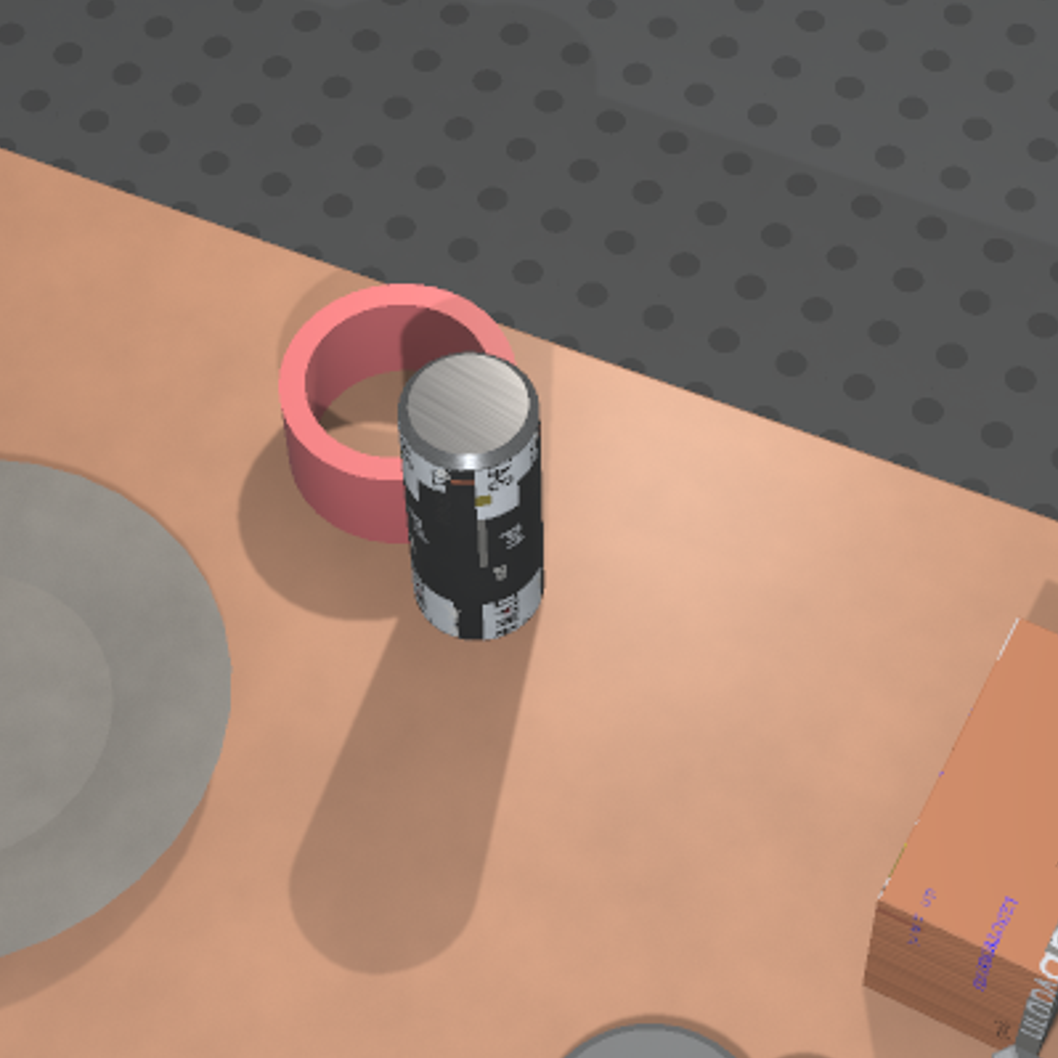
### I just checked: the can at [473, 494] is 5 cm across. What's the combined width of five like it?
25 cm

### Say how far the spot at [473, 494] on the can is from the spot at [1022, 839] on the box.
23.5 cm

